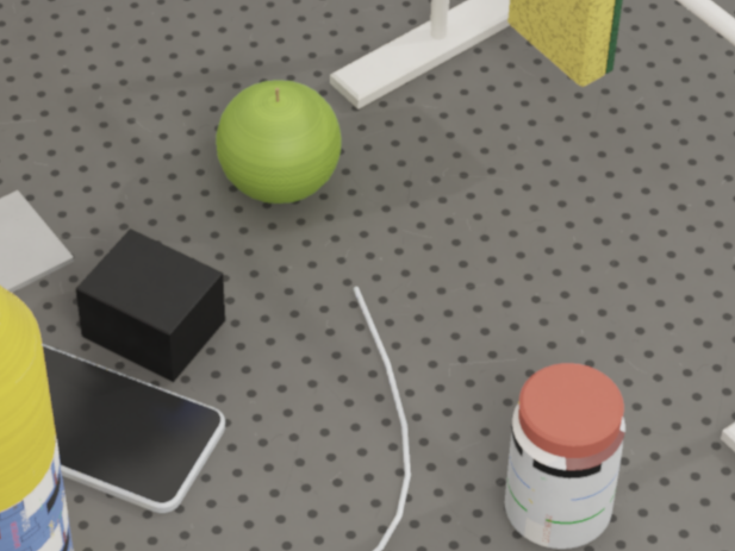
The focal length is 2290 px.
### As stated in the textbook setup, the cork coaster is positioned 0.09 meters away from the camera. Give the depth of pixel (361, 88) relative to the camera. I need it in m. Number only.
1.5

